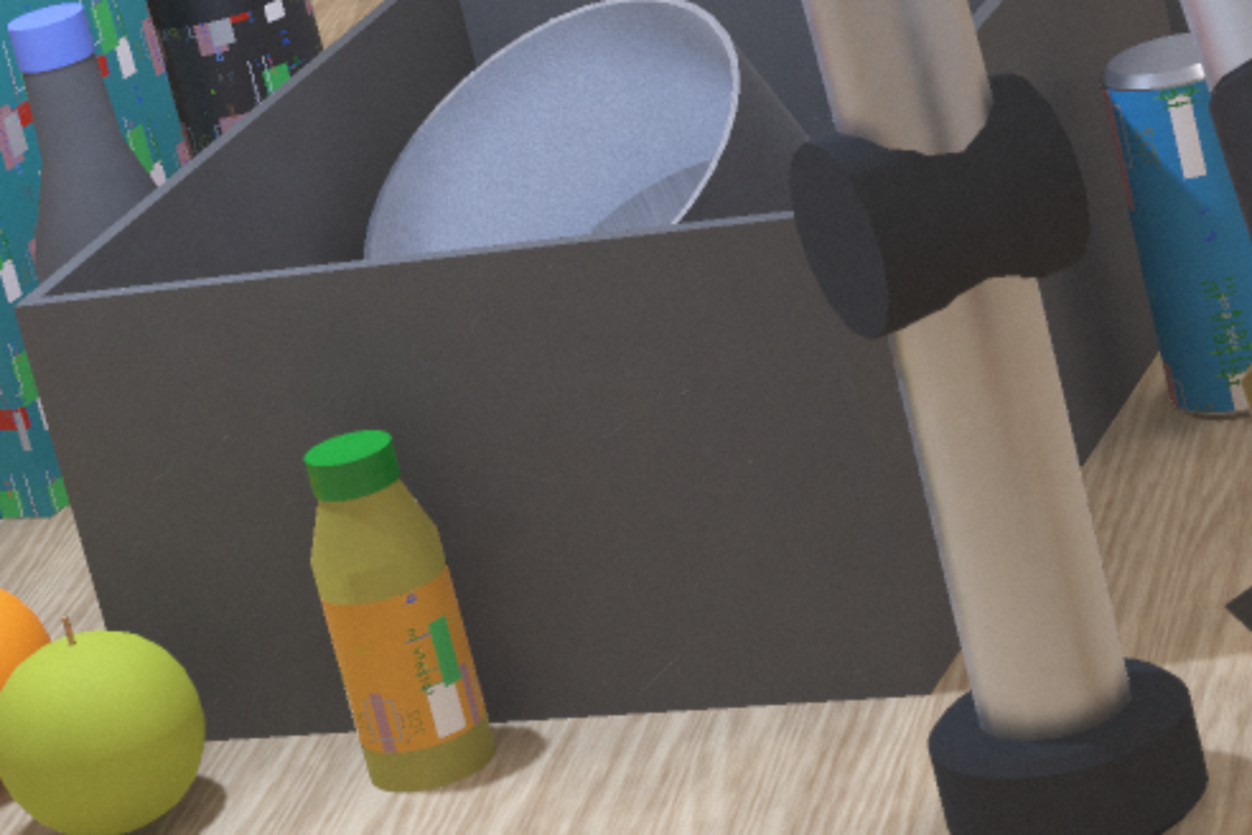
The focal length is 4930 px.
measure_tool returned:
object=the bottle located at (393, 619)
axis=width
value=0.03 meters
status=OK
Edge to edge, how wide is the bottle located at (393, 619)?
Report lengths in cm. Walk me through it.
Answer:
Physical span = 3.0 cm, as given
There's nothing to calculate: the width is 3.0 cm.
